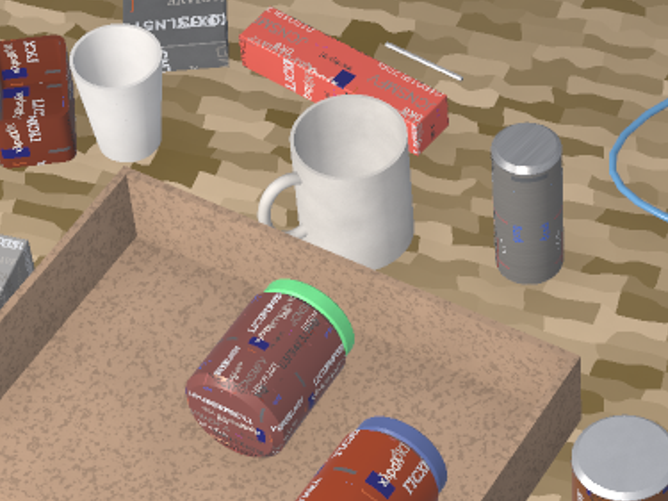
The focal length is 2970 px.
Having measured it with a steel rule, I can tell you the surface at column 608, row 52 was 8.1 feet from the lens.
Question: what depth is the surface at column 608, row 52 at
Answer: 8.1 feet

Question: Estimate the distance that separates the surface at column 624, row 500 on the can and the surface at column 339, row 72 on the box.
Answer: 1.8 feet

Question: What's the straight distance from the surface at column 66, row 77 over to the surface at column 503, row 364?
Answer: 1.5 feet

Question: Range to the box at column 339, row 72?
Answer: 8 feet

